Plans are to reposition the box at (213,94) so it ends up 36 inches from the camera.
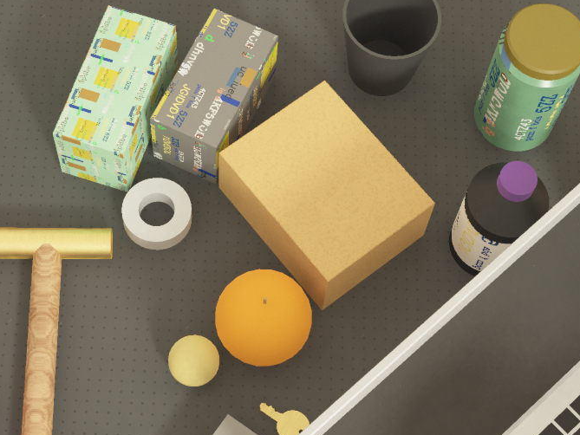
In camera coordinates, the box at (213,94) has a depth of 46.6 inches.
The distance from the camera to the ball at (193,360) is 44.3 inches.
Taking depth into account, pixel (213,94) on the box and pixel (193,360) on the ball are 9.1 inches apart.
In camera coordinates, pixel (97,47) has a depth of 47 inches.
